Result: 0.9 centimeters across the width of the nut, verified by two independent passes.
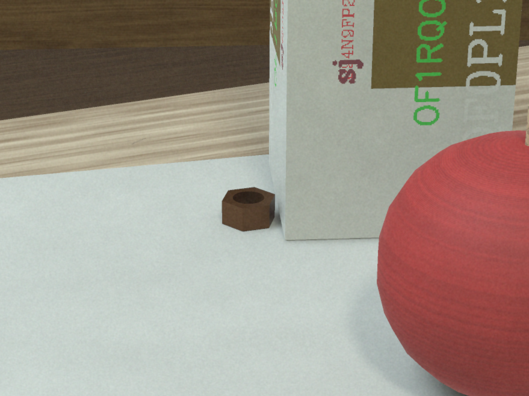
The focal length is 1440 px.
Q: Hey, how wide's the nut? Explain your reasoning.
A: Actual span: about 0.9 cm, as given
Answer: 0.9 cm
